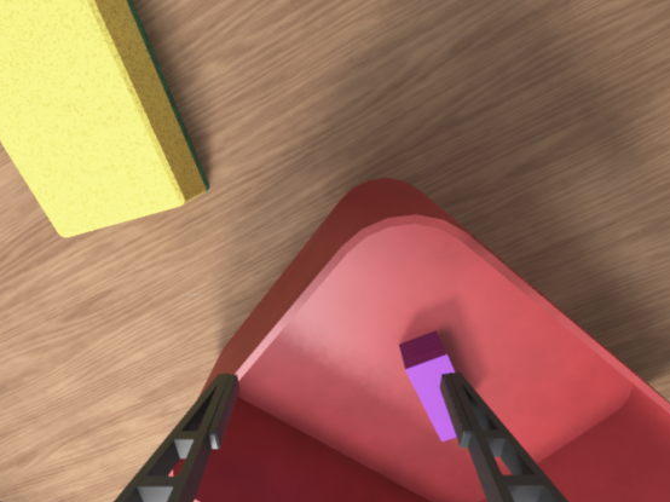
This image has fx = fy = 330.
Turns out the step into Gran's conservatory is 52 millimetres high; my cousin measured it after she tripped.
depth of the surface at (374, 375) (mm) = 245
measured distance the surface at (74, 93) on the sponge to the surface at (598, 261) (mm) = 297
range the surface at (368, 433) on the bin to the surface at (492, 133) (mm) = 236
